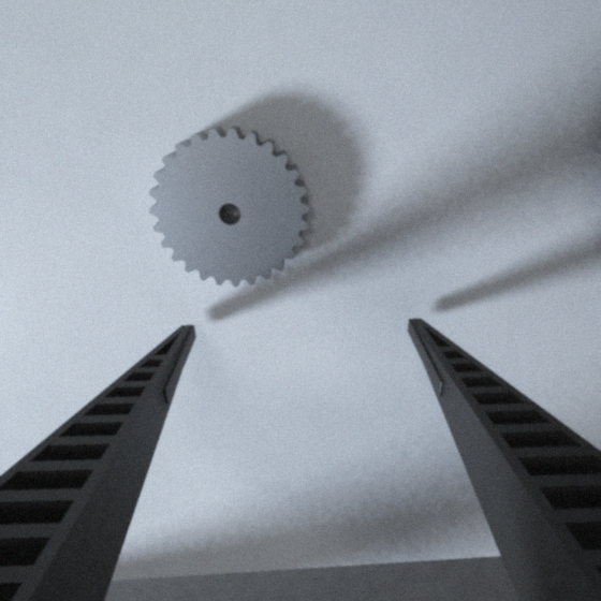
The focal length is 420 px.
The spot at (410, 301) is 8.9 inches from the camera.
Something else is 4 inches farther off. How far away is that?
That comes to 12.9 inches.
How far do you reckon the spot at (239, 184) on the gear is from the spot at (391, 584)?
It comes to 98 inches.
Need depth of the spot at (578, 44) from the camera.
It's 6.9 inches away.
